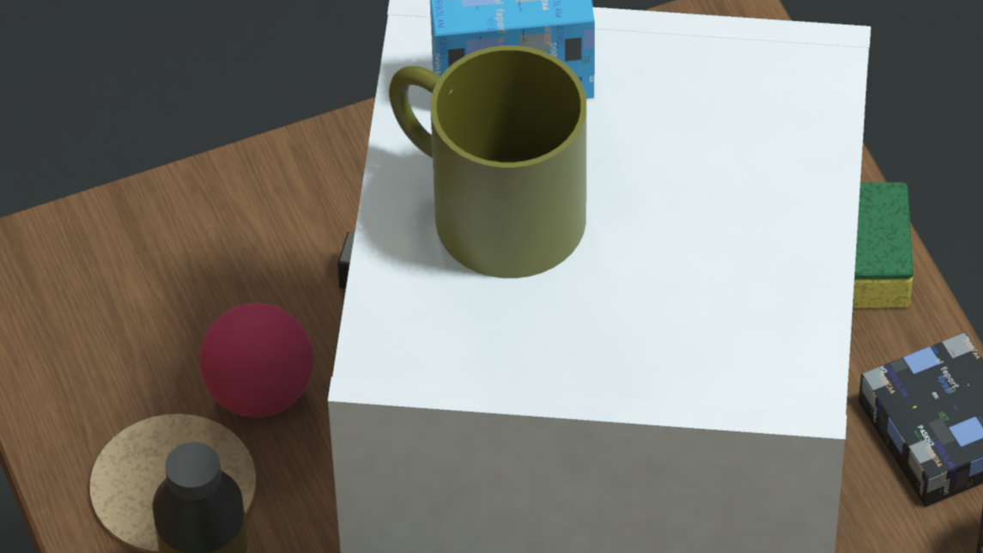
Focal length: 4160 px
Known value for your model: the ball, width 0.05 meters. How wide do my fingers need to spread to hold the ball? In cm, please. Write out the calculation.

Real size ≈ 5.0 cm (from the question)
No estimate is needed, so the answer is 5.0 cm.
